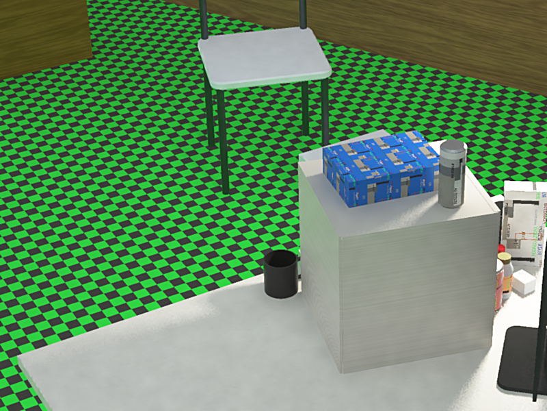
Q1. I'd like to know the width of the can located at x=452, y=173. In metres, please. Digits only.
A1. 0.05

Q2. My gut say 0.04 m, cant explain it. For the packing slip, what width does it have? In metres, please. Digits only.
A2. 0.05

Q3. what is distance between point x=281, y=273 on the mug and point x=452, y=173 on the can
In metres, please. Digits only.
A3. 0.53

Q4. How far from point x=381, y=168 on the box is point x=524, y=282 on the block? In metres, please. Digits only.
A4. 0.5

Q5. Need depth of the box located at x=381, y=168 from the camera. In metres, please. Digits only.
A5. 2.77

